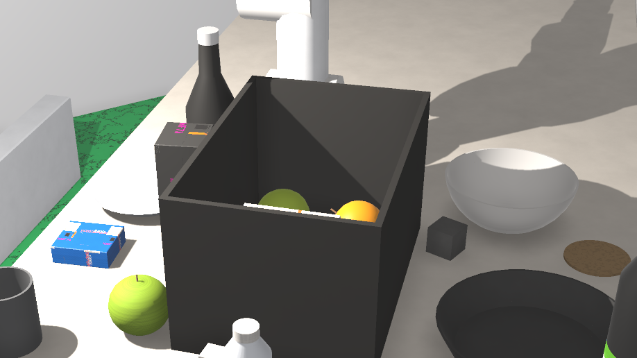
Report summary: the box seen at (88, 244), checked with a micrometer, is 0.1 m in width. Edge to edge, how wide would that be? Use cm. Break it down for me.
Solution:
True span ≈ 10.0 cm, as given
So the width is 10.0 cm.
